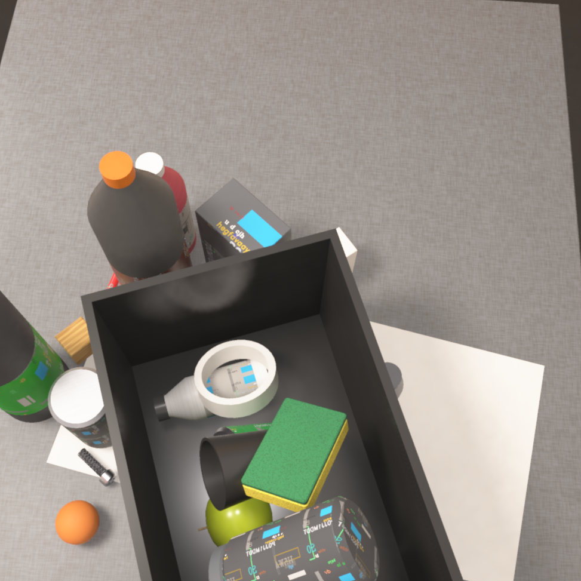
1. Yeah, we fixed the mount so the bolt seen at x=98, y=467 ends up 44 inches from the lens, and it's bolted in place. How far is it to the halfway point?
22 inches
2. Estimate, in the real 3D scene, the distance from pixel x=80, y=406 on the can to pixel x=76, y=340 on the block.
7 inches
